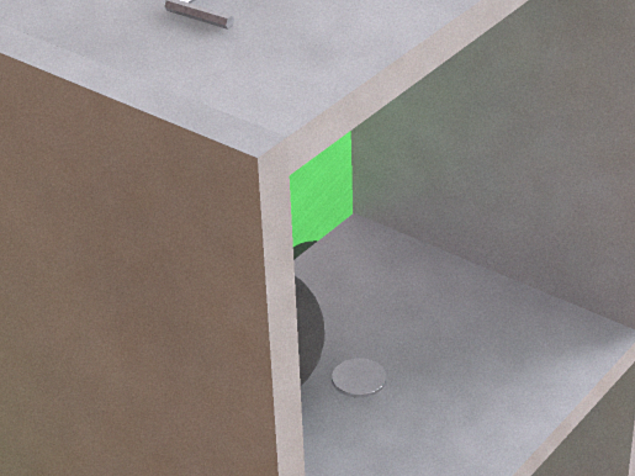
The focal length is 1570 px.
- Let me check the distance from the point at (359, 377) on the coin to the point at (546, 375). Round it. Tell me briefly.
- Close to 8 centimeters.
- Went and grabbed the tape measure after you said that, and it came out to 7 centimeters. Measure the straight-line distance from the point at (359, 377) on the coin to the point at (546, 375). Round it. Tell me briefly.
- No need to estimate: it's 7 centimeters.
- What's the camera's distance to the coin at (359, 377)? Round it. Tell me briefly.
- 59 centimeters from the camera.
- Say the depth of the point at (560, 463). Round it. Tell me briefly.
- It's 67 centimeters away.
